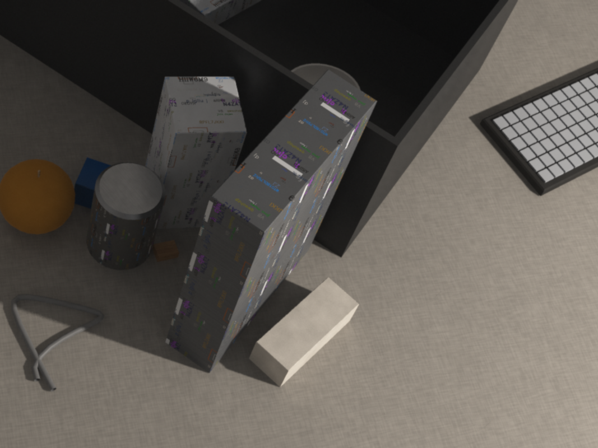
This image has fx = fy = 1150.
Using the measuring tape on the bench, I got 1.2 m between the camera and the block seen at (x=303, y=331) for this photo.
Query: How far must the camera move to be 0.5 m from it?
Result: 0.7 m
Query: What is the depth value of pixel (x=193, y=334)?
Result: 1.155 m
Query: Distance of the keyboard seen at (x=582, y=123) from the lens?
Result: 1.502 m
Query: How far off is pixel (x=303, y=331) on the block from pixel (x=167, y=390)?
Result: 0.152 m
